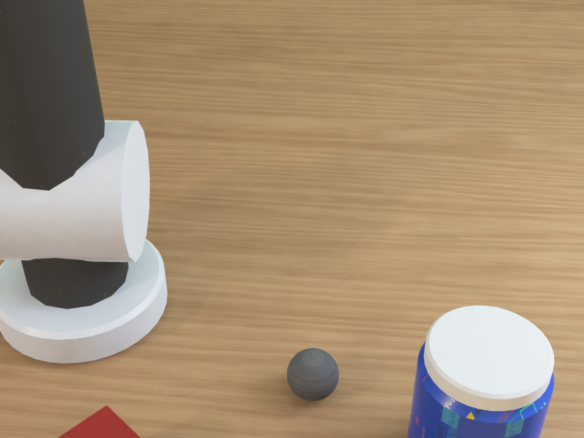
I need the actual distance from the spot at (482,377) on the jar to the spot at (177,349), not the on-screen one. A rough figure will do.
roughly 27 cm
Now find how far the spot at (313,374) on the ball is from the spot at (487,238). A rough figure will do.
roughly 27 cm
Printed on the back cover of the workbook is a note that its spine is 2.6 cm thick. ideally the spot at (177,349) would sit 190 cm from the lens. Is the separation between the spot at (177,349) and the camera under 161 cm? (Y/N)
Y
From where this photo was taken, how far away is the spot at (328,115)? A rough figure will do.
roughly 98 cm
